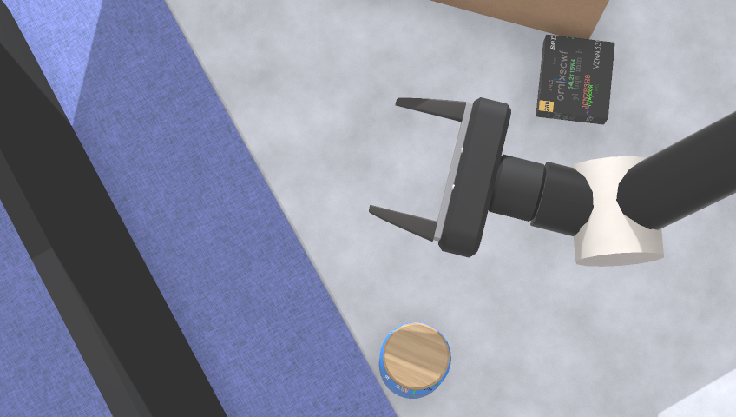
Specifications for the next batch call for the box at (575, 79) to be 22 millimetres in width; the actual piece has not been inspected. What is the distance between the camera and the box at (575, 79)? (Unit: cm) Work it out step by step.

Actual size ≈ 7.1 cm
Endpoints: (540, 76), (610, 83)
Size in the image = √((610 - 540)² + (83 - 76)²) = 70 px
Focal length ≈ 1330 px
Depth = focal length · actual size / size in the image = 1330 · 7.1 / 70 = 134.9 cm
